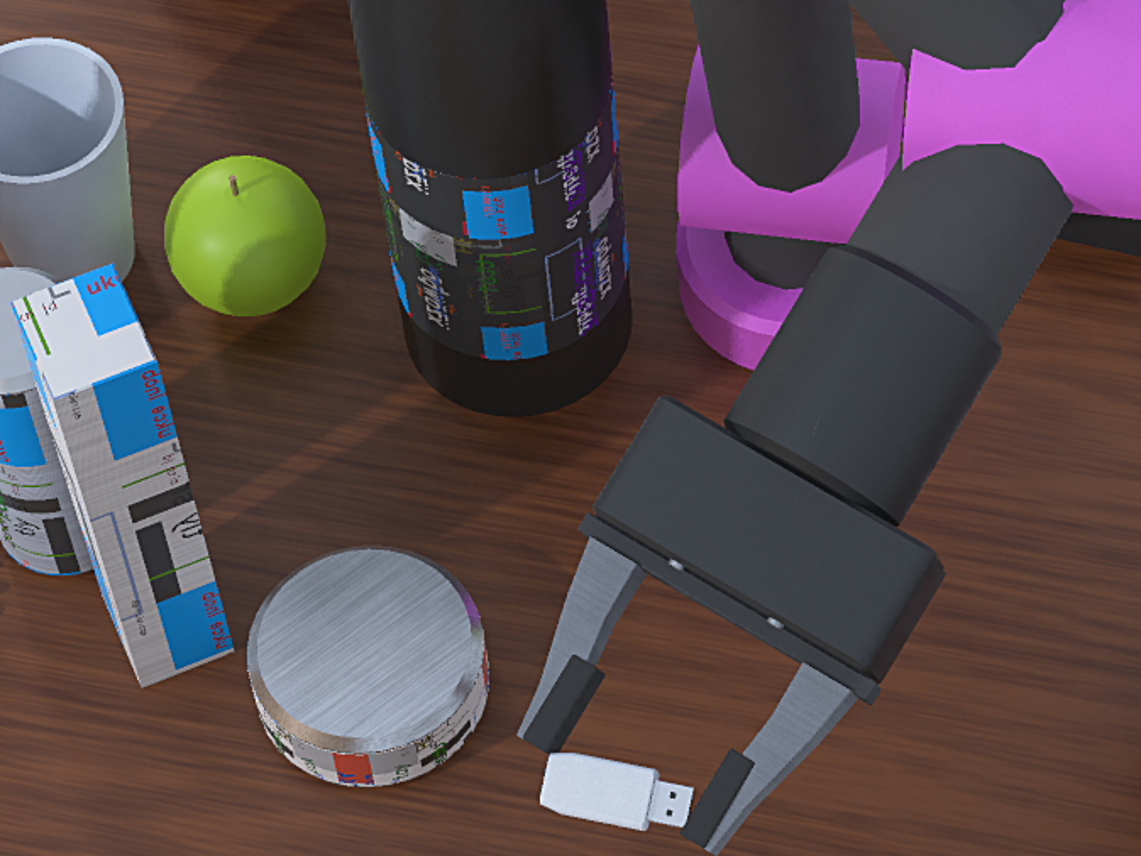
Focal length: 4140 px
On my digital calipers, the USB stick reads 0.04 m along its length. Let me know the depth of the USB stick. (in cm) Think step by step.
Real size = 4.0 cm (given)
Edges: (544, 779), (692, 808)
Size in the image = √((692 - 544)² + (808 - 779)²) = 151 px
Distance = focal length × real size / size in the image = 4140 × 4.0 / 151 = 109.7 cm
